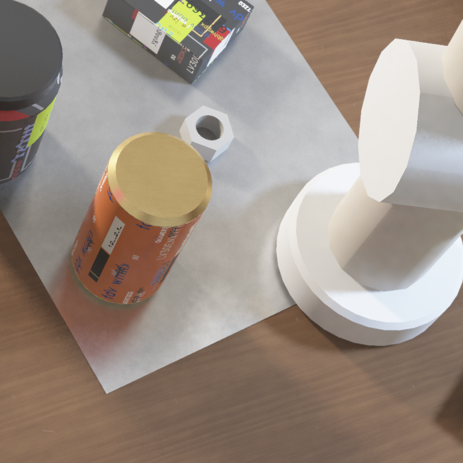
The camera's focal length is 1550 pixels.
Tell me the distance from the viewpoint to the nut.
110.7 centimetres
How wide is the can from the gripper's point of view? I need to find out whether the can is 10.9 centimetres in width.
6.4 centimetres
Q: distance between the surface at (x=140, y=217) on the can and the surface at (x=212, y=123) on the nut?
19.8 centimetres
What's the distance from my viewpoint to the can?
92.8 centimetres
